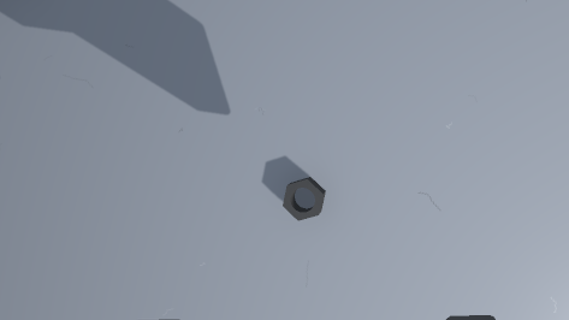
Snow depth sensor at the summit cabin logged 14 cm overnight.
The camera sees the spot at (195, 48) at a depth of 15 cm.
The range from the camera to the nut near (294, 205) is 14 cm.
